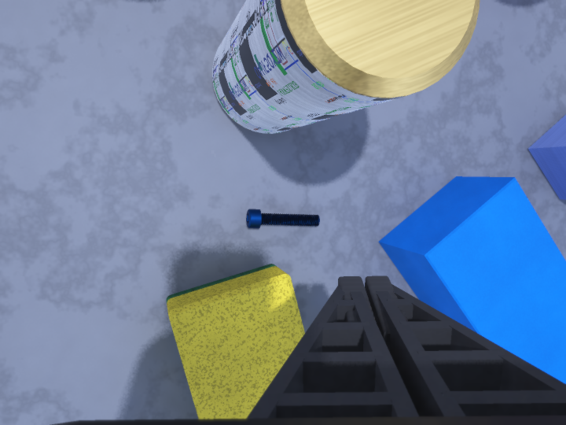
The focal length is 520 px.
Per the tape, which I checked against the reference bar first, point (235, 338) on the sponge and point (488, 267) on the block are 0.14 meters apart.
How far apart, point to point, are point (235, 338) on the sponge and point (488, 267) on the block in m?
0.14 meters
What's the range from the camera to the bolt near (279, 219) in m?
0.3 meters
